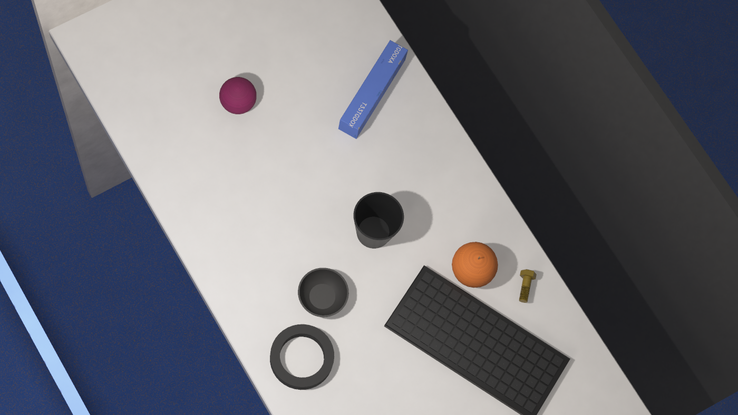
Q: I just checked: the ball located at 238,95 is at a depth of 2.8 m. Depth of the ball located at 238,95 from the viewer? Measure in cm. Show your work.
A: Depth ≈ 280.0 cm, as given
No estimate is needed, so the answer is 280.0 cm.
